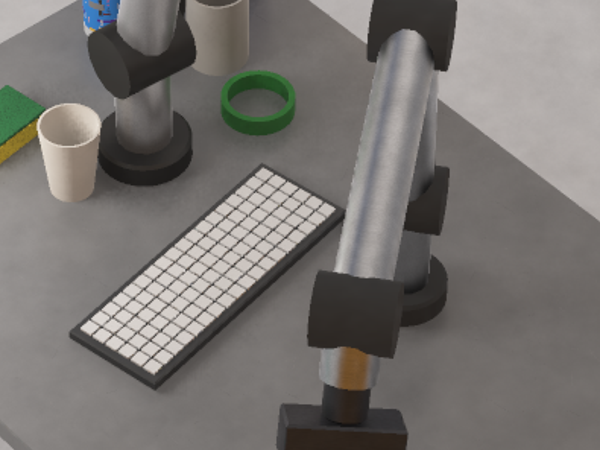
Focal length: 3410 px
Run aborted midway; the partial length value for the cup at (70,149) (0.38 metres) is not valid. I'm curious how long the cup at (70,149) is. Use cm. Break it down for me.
Distance from the camera ≈ 410.8 cm
Endpoints: (68, 104), (68, 201)
Apparent span = 201 - 104 = 97 px
True span = distance from the camera · apparent span / focal length = 410.8 · 97 / 3410 = 11.7 cm
